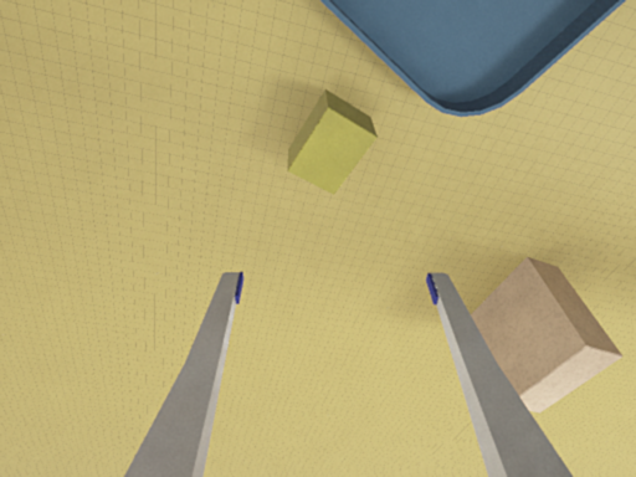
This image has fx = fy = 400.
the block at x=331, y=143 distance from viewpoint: 23.1 cm
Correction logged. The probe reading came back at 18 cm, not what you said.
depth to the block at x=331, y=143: 18 cm
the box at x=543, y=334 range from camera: 23.2 cm
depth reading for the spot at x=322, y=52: 17.8 cm
